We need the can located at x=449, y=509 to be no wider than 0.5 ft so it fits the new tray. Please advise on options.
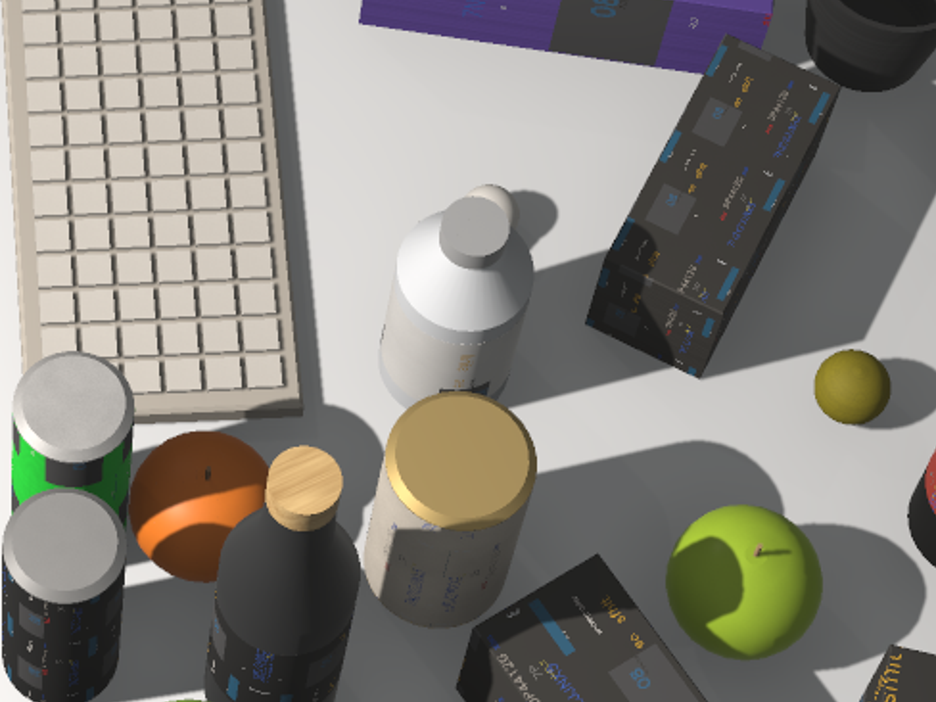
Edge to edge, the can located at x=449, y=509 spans 0.2 ft.
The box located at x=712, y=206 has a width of 0.2 ft.
